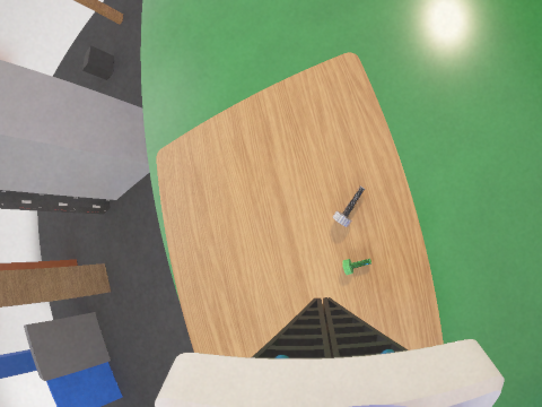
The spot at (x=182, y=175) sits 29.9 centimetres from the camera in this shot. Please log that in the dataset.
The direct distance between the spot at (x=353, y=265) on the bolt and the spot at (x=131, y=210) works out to 184.8 centimetres.
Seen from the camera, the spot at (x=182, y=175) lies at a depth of 29.9 centimetres.
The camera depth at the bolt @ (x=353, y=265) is 19.6 centimetres.
